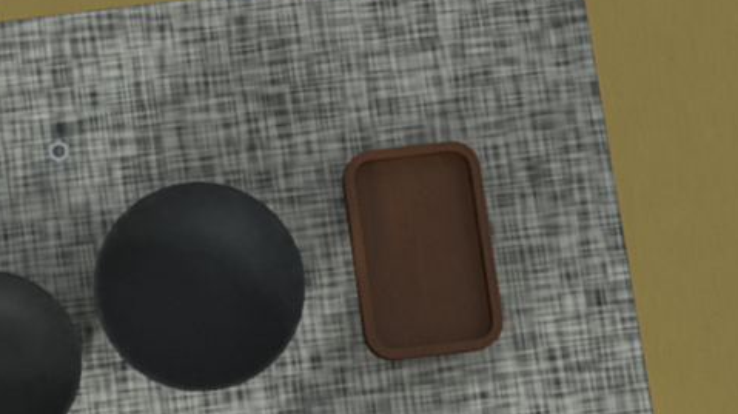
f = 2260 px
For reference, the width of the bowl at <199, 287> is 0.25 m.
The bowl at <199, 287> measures 0.25 m across.
